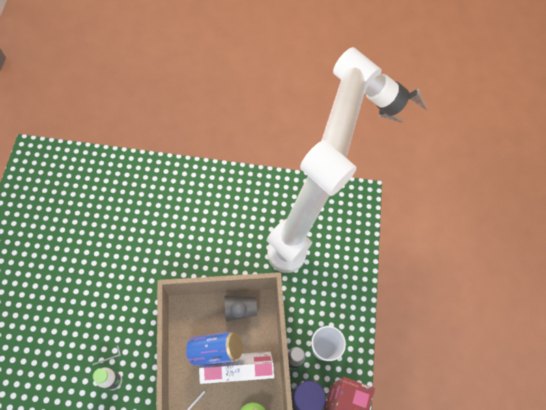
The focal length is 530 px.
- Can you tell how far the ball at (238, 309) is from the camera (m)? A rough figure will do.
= 1.3
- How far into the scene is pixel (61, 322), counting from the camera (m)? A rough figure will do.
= 1.4
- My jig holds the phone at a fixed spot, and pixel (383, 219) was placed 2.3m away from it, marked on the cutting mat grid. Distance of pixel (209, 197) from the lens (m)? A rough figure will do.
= 1.5
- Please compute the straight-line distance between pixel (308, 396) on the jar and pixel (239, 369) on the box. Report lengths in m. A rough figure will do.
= 0.2
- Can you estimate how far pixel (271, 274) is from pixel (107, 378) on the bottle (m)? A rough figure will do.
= 0.5
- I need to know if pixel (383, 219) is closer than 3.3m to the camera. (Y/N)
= Y.
